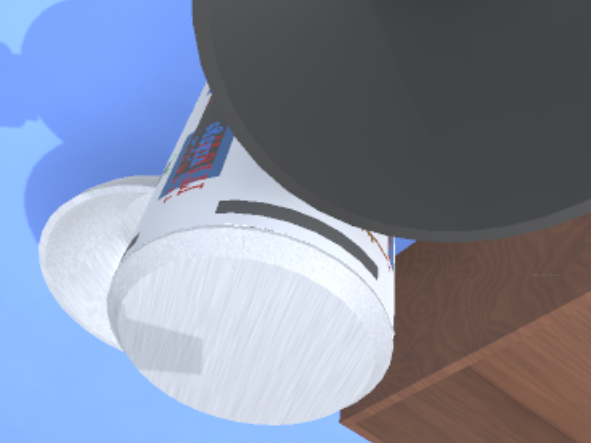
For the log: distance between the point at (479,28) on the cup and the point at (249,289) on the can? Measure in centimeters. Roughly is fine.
10
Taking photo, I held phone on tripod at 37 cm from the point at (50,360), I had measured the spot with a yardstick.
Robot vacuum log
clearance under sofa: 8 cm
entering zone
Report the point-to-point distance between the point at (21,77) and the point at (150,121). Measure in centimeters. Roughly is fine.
5
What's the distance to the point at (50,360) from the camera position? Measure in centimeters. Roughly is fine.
37
